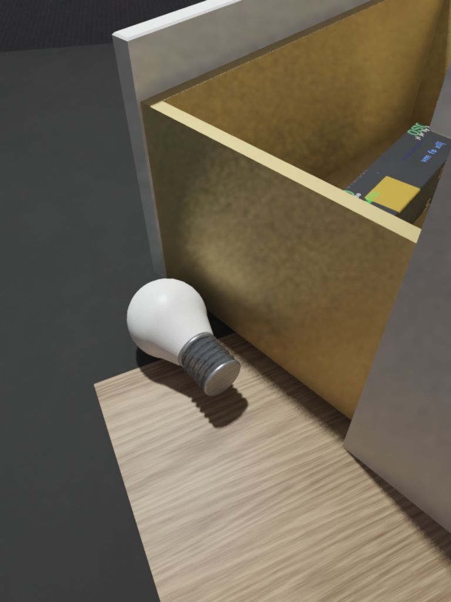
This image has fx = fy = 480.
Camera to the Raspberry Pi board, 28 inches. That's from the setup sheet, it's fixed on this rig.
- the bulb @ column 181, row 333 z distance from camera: 11 inches
